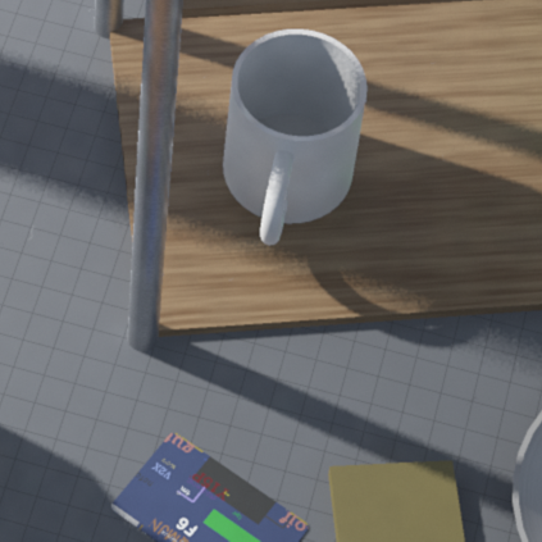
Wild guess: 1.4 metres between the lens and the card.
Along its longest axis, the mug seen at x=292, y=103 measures 0.1 metres.
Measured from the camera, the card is 1.36 metres away.
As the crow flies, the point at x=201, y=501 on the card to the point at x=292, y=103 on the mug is 0.23 metres.
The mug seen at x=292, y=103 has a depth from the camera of 1.48 metres.
